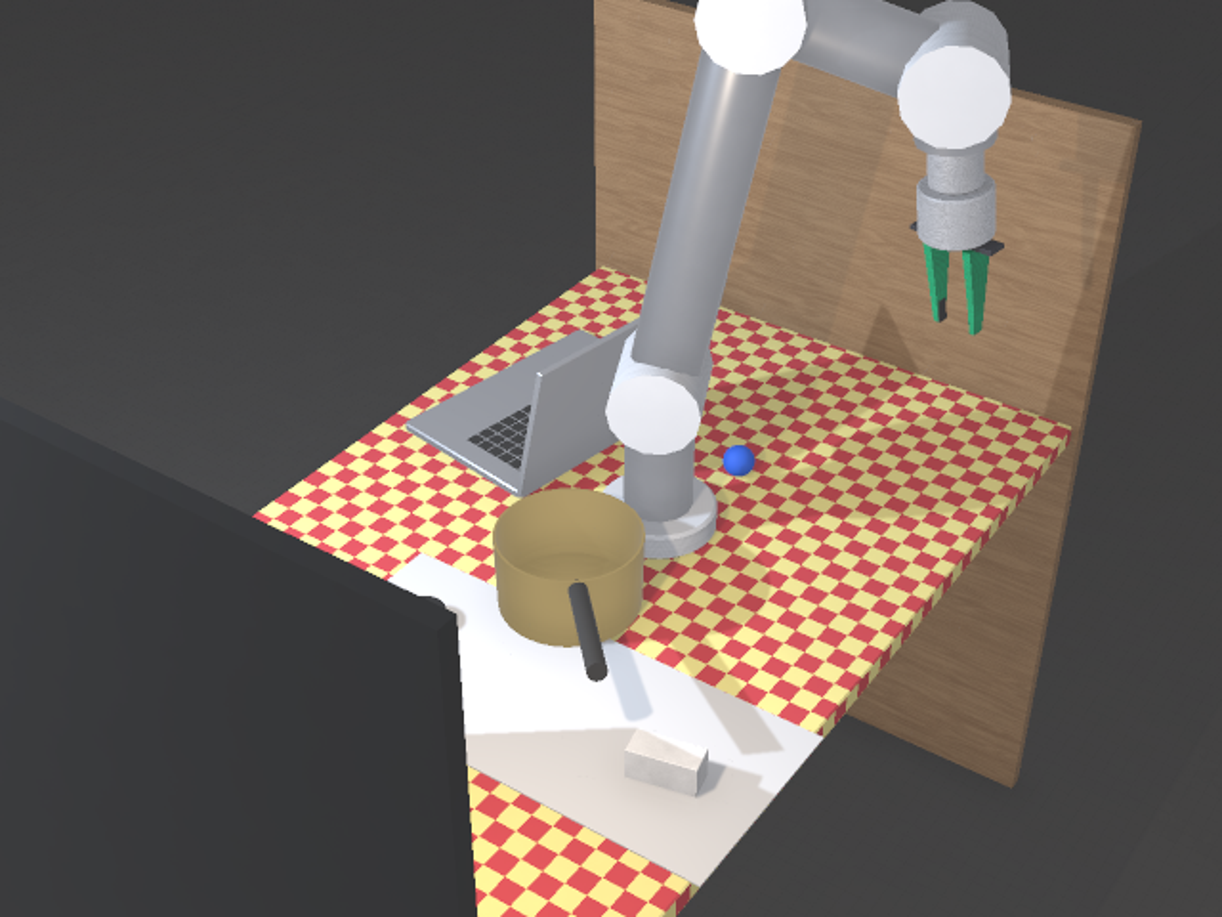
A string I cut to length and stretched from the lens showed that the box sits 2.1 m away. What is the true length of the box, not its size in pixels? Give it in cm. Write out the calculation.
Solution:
Depth = 210.0 cm (as stated)
Edges: (625, 750), (705, 774)
Apparent span = √((705 - 625)² + (774 - 750)²) = 84 px
Focal length ≈ 1770 px
Physical span = depth · apparent span / focal length = 210.0 · 84 / 1770 = 10.0 cm
